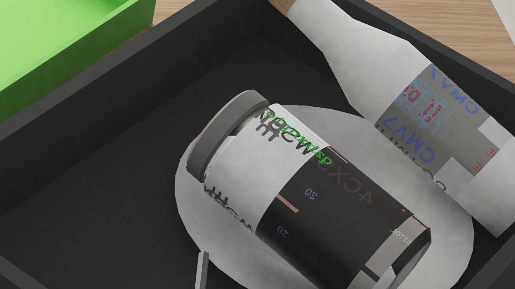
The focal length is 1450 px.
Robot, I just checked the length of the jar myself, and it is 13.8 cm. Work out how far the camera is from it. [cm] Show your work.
Real size = 13.8 cm (your figure)
Edge pixels: (209, 121), (402, 281)
Apparent size = √((402 − 209)² + (281 − 121)²) = 251 px
Distance from the camera = focal length × real size ÷ apparent size = 1450 × 13.8 ÷ 251 = 79.7 cm
